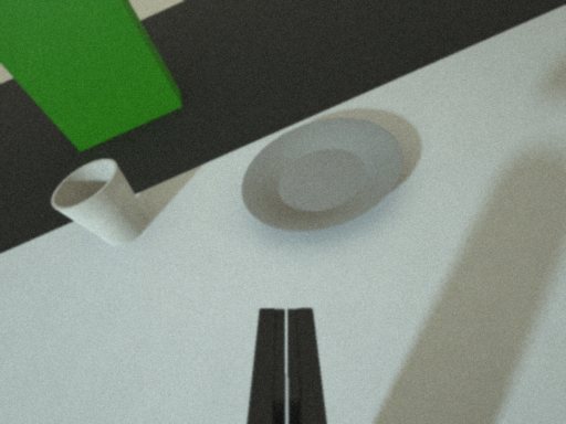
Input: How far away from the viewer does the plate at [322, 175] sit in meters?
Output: 0.377 m
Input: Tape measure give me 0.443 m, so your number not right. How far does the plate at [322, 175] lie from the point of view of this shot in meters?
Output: 0.443 m
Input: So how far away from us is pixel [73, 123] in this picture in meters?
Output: 2.314 m
